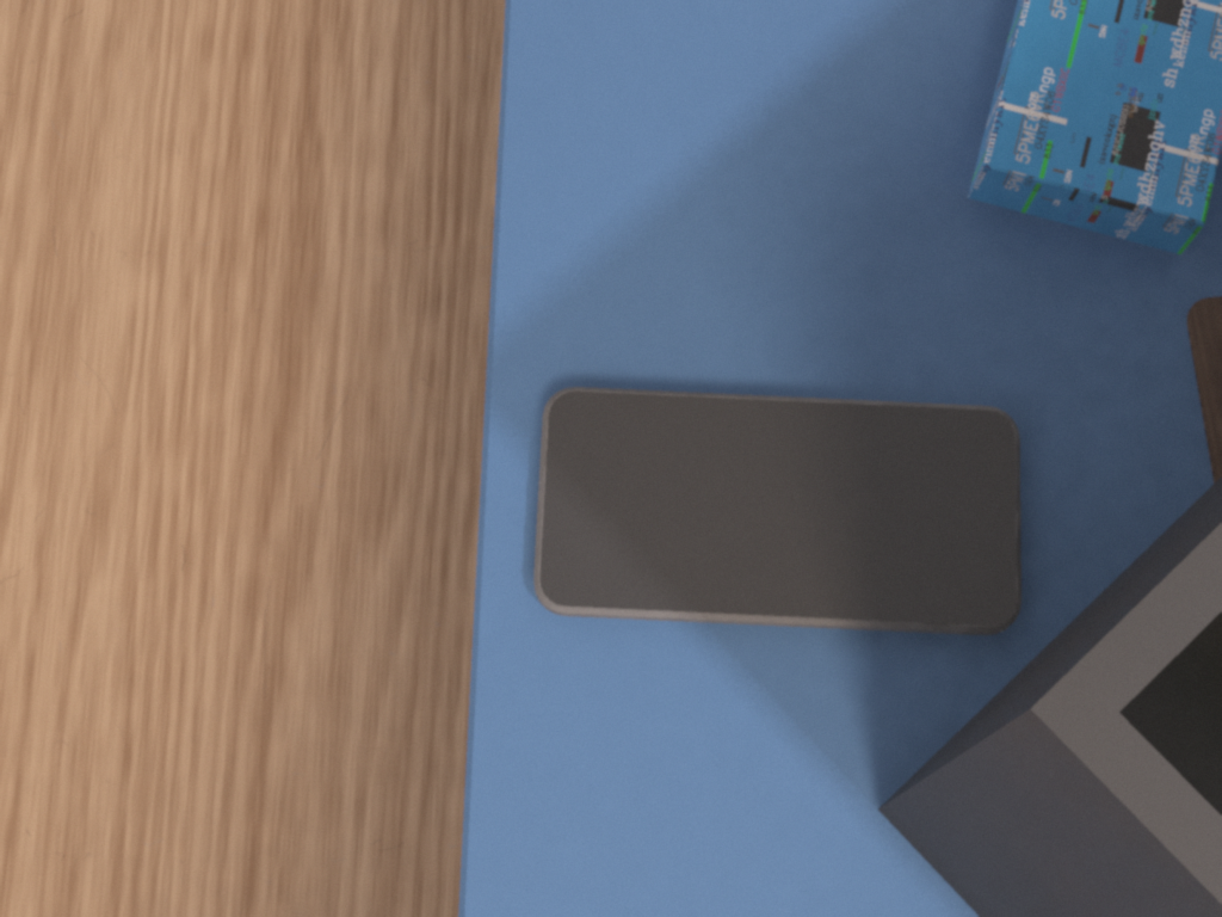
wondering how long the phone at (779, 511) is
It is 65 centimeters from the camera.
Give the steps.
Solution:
Distance from the camera = 65.0 cm (your figure)
Edge pixels: (538, 500), (1020, 522)
Apparent size = sqrt((1020 - 538)^2 + (522 - 500)^2) = 483 px
Focal length ≈ 2020 px
Actual size = distance from the camera * apparent size / focal length = 65.0 * 483 / 2020 = 15.5 cm
